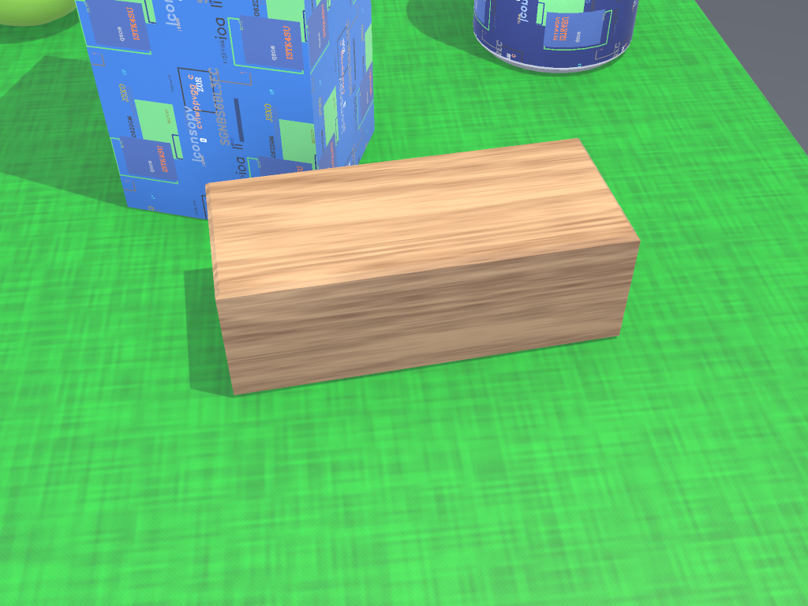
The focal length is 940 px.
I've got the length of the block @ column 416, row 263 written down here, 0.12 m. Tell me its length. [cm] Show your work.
Physical size = 12.0 cm (your figure)
So the length is 12.0 cm.
